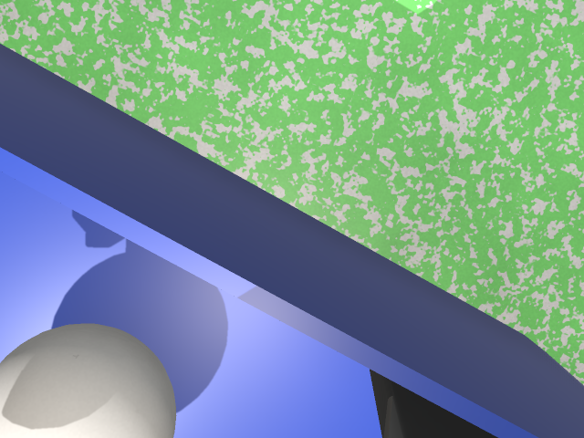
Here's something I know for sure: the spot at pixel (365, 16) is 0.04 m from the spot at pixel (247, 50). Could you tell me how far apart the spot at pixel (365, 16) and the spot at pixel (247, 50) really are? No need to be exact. 0.04 m
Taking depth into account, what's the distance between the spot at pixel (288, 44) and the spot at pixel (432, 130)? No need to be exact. 0.06 m
